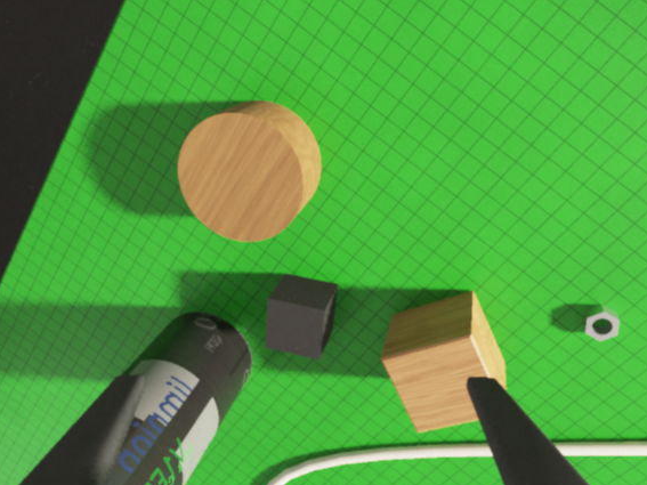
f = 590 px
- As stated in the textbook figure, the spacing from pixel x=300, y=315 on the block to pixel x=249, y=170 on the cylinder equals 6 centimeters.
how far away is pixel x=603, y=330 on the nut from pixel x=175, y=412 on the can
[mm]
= 160
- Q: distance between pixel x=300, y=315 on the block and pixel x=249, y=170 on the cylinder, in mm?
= 60
